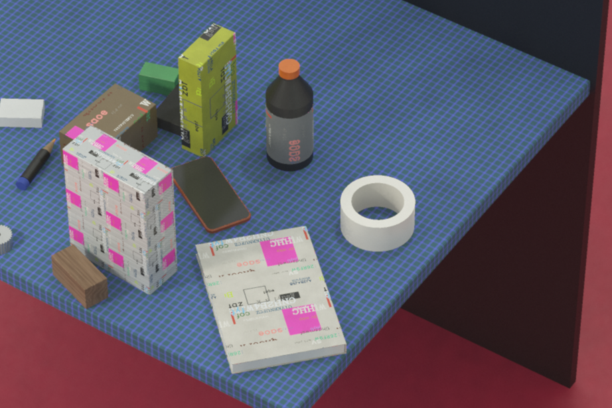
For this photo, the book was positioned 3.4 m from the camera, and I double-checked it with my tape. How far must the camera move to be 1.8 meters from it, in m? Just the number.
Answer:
1.6
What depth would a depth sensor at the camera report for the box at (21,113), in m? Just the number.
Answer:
3.62
